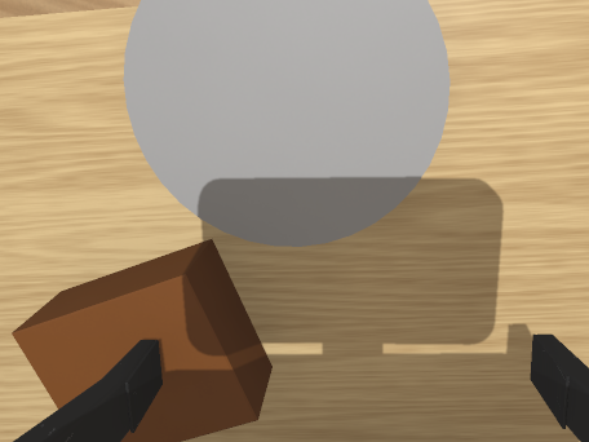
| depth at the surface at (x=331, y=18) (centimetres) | 12.7 |
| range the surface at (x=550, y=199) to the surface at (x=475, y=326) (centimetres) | 4.4 |
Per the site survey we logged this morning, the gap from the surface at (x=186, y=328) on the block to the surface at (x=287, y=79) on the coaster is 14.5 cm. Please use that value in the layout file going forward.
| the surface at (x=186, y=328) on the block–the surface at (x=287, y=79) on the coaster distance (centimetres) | 14.5 |
